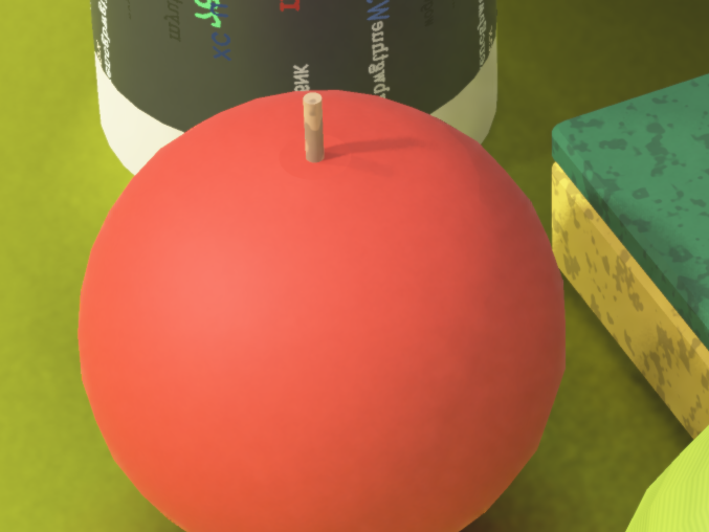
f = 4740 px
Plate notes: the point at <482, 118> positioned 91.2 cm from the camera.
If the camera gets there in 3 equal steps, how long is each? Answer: Going by the figure you gave, it's 30.4 cm.
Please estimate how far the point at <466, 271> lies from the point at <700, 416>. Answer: It comes to 7.5 cm.
